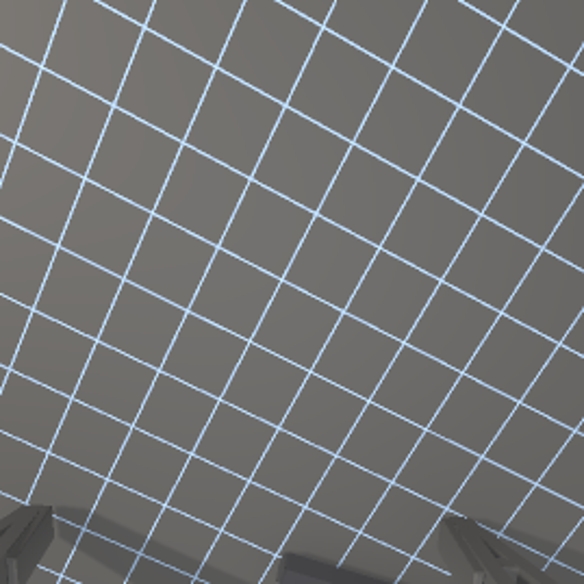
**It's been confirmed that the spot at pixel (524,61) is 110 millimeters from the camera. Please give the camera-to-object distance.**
110 millimeters.

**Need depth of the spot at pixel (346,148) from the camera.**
~111 millimeters.

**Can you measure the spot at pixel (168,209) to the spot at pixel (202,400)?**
~34 millimeters.

